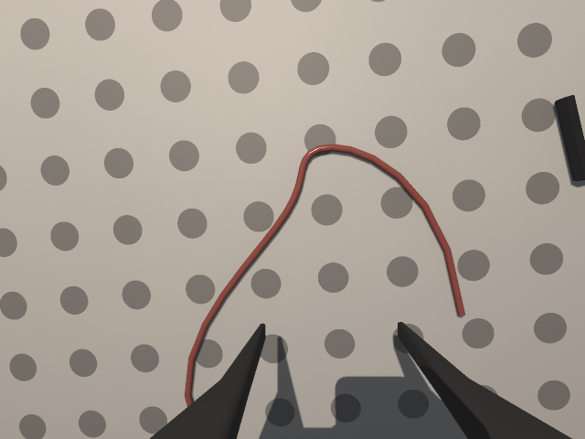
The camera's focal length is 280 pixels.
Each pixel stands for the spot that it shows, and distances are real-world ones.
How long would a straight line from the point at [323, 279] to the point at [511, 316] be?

Approximately 10.1 cm

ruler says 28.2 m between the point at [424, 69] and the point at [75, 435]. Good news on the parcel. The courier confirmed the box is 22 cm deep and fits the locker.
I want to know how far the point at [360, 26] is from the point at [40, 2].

Approximately 17.1 cm

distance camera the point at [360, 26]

Approximately 14.5 cm

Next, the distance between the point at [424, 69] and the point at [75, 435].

That 28.2 m doesn't fit this picture. I'd estimate 28.2 cm.

